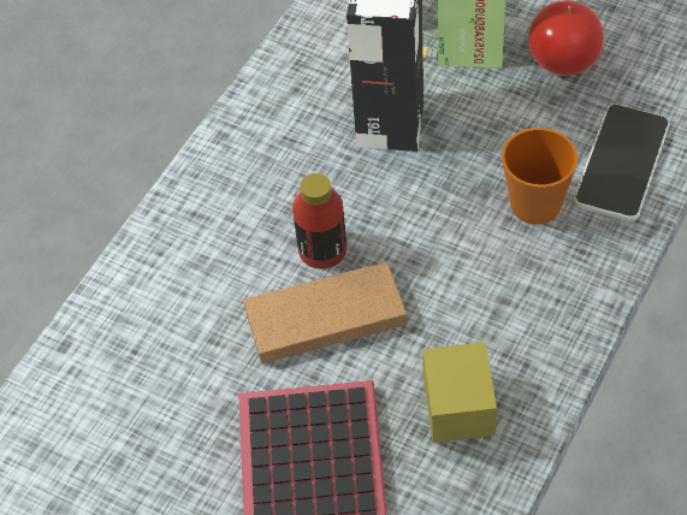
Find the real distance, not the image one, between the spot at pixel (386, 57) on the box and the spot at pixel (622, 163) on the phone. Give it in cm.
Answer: approximately 29 centimeters
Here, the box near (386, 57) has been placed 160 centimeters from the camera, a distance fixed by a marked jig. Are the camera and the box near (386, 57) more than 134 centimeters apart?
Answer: yep
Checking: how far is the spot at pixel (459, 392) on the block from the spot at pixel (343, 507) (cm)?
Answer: approximately 15 centimeters
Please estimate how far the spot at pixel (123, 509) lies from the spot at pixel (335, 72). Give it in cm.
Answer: approximately 58 centimeters
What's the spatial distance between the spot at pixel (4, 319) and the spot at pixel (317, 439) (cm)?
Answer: approximately 124 centimeters
